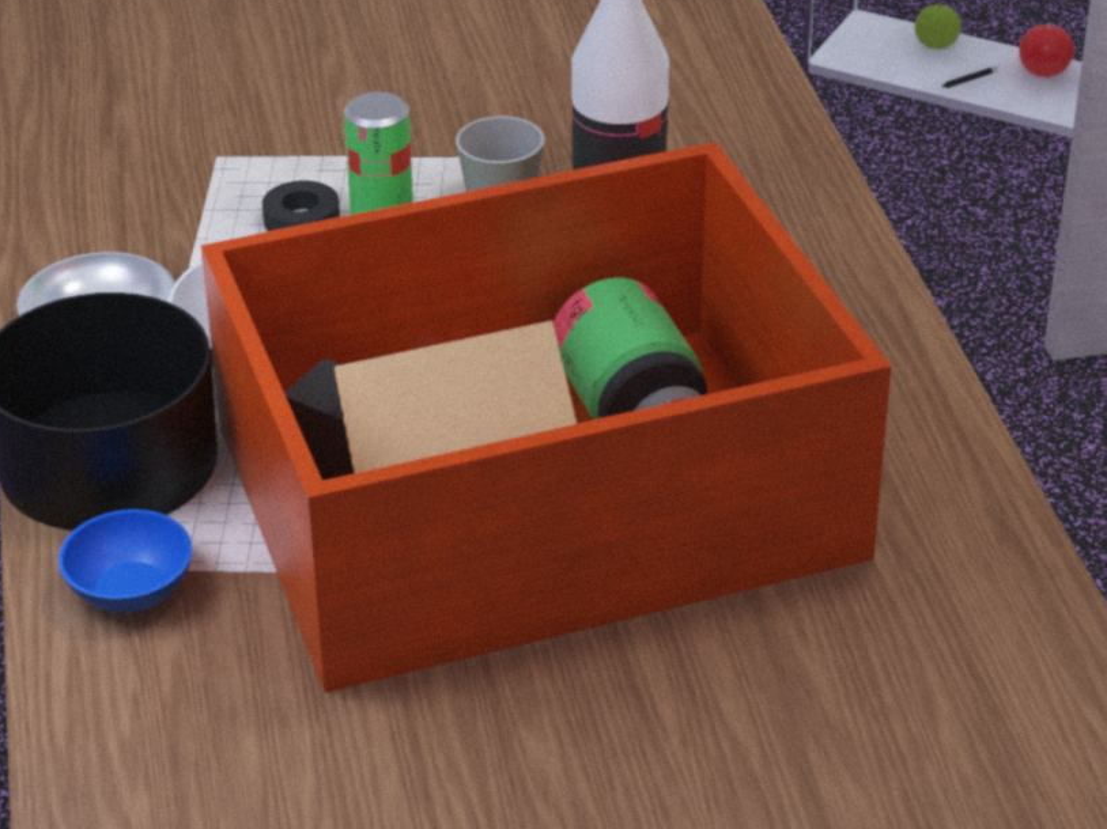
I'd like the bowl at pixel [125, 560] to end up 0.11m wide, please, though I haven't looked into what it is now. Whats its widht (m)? The width of the bowl at pixel [125, 560] is 0.09m.
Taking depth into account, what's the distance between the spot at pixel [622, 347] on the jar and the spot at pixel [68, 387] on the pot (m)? The vector from the spot at pixel [622, 347] on the jar to the spot at pixel [68, 387] on the pot has a length of 0.43m.
